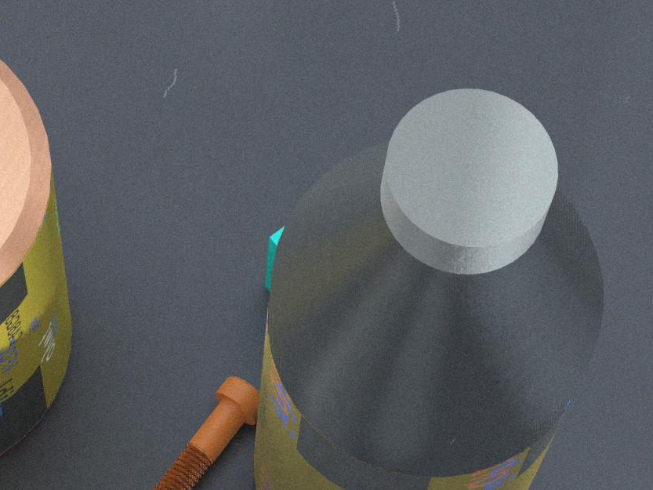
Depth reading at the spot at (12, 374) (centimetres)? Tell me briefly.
Roughly 55 cm from the viewpoint.
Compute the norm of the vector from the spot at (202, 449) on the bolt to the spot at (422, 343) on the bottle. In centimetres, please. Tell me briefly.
Straight line: 15.7 cm.
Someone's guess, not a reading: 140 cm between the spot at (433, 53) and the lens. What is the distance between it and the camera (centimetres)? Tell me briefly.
64.4 cm.
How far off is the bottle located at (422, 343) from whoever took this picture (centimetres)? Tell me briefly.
44.3 cm, roughly.
